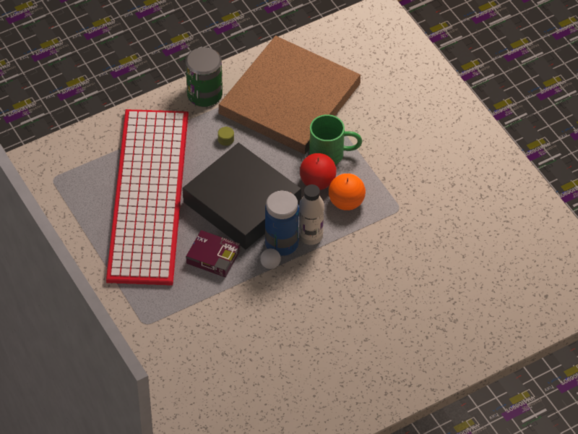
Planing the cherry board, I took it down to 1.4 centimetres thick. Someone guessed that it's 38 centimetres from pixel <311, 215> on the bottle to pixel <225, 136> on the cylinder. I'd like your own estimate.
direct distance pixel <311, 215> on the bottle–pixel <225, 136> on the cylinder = 32 centimetres
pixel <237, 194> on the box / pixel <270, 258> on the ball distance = 16 centimetres
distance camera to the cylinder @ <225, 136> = 441 centimetres
